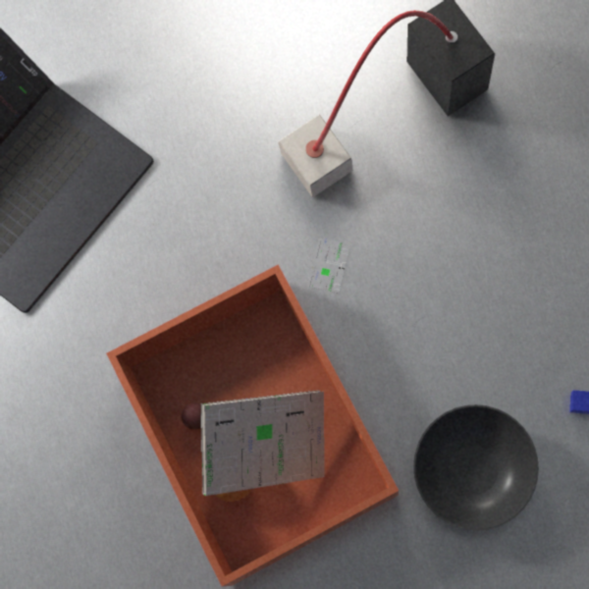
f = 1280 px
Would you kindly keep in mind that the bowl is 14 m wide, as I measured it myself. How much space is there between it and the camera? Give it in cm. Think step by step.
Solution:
14 m can't be right, so I'll go by the picture.
Actual span ≈ 19.6 cm
Edge pixels: (431, 423), (520, 512)
Span in the image = sqrt((520 - 431)^2 + (512 - 423)^2) = 126 px
Distance = focal length * actual span / span in the image = 1280 * 19.6 / 126 = 199.1 cm
